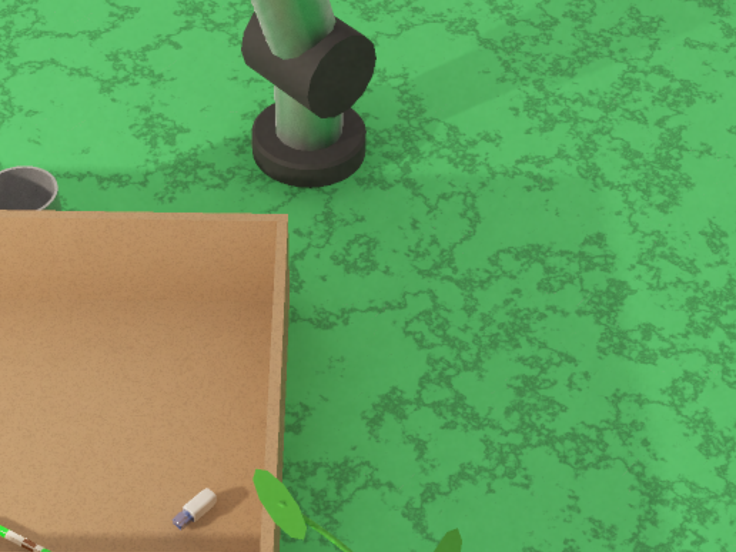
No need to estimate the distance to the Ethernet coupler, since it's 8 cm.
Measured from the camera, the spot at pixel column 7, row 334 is 137 cm away.
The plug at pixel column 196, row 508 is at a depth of 122 cm.
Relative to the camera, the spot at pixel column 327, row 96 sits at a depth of 146 cm.
